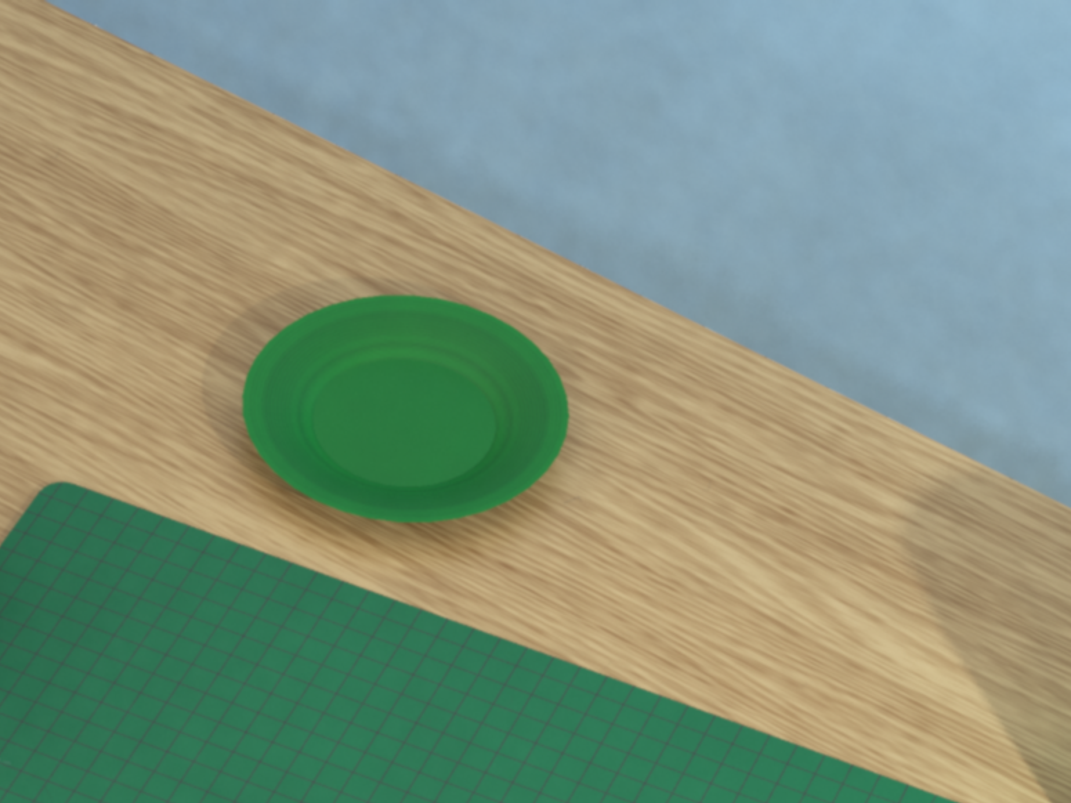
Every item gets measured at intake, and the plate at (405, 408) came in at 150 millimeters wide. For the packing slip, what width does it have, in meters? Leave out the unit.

0.15

